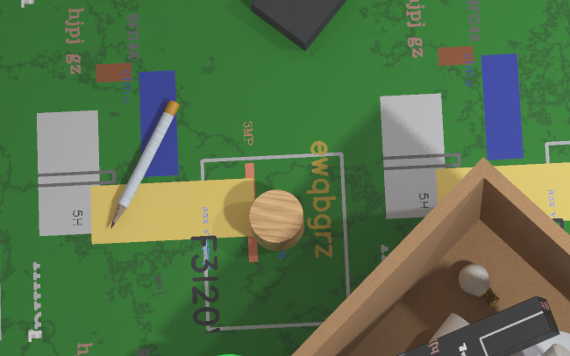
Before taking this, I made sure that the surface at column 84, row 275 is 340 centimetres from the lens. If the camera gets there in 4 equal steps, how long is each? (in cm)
That would be 85 centimetres.
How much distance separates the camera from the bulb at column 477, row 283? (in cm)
335 centimetres from the camera.
